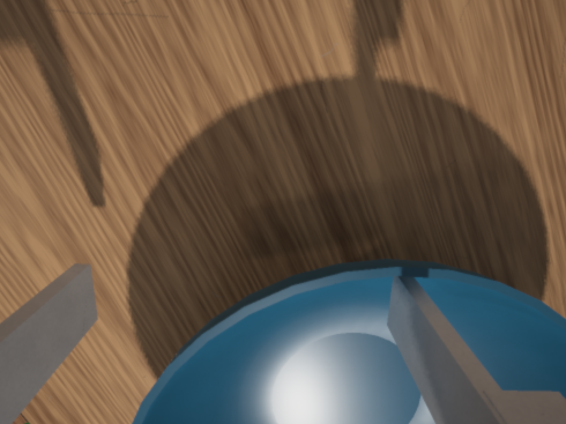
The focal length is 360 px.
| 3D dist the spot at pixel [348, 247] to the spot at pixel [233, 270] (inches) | 2 |
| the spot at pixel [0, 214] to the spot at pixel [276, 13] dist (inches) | 5.4 |
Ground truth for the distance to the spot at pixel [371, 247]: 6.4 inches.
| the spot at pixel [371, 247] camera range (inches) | 6.4 |
